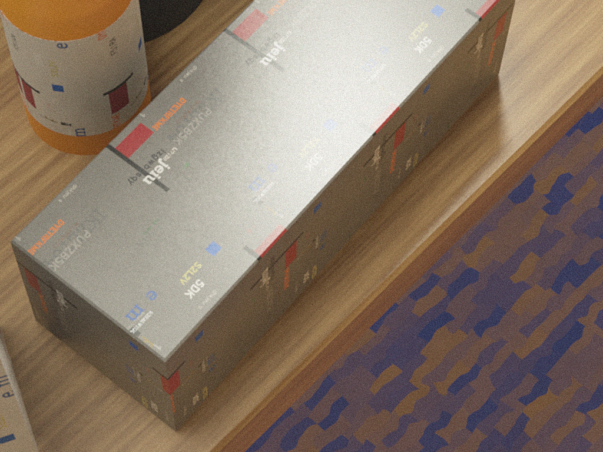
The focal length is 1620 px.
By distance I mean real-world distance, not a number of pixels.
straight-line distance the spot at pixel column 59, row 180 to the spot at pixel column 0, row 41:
7.1 cm
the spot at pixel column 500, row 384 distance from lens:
131.7 cm
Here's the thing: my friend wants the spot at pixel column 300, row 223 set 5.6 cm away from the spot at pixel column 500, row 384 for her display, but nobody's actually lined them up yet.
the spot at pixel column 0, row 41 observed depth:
66.5 cm
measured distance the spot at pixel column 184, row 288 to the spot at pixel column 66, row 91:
10.3 cm
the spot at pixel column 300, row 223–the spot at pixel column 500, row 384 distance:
78.5 cm
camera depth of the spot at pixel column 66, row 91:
59.9 cm
